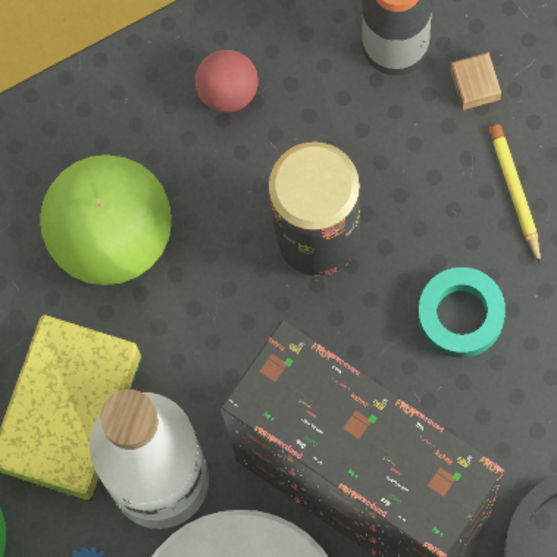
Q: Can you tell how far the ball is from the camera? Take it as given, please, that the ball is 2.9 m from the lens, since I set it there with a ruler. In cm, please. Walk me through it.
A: Depth = 290.0 cm (given)
Answer: 290.0 cm
